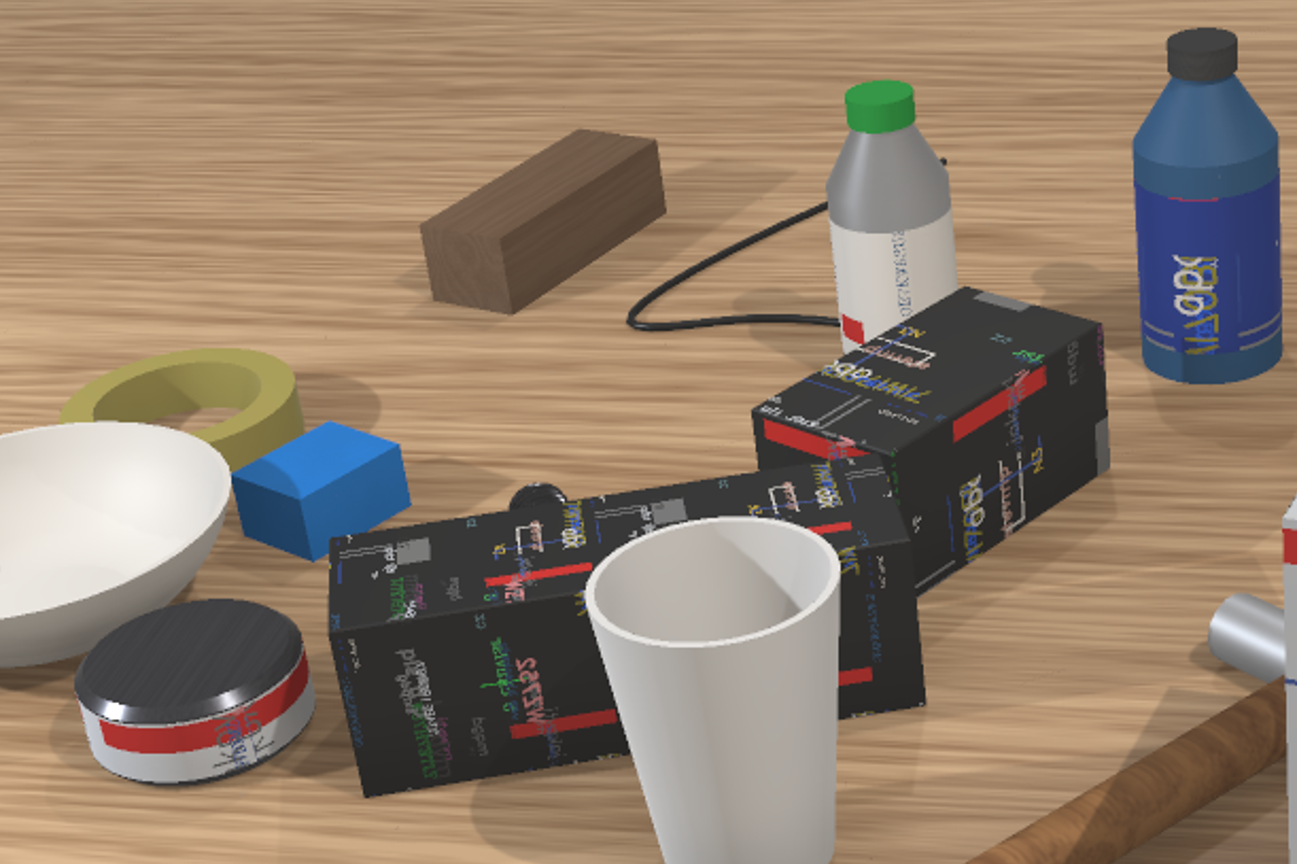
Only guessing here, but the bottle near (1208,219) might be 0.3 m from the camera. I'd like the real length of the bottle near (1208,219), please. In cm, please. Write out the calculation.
Distance from the camera: about 121.9 cm
Opposite edges: (1200, 28), (1215, 382)
Size in pixels = sqrt((1215 - 1200)^2 + (382 - 28)^2) = 354 px
Focal length: about 2810 px
Physical size = distance from the camera * size in pixels / focal length = 121.9 * 354 / 2810 = 15.4 cm
